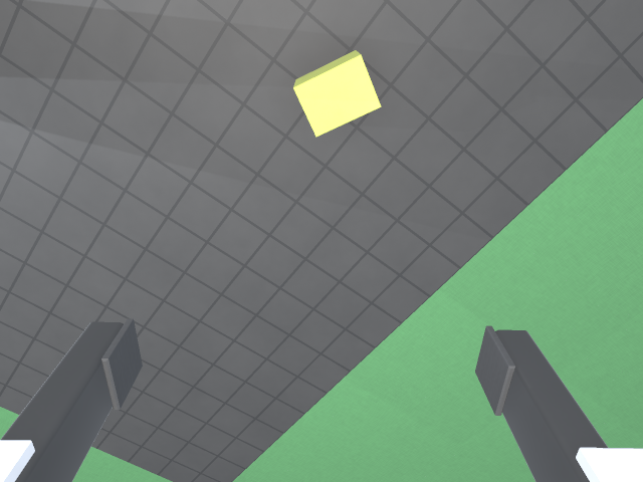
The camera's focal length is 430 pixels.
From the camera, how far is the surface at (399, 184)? The camera is 17.9 in from the surface at (399, 184).
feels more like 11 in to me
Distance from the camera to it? Estimated at 17.9 in.
